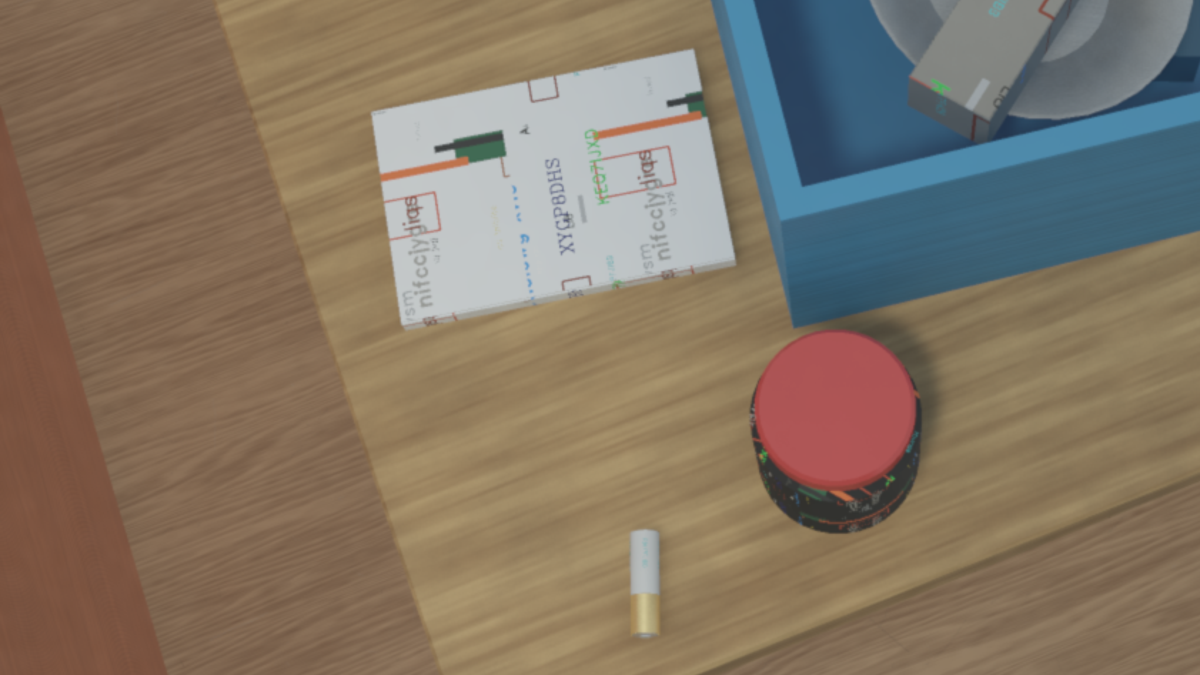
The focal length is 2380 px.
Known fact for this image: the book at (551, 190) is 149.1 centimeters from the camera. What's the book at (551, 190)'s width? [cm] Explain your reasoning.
Depth = 149.1 cm, as given
Edges: (527, 81), (569, 297)
Apparent size = √((569 - 527)² + (297 - 81)²) = 220 px
Real size = depth · apparent size / focal length = 149.1 · 220 / 2380 = 13.8 cm
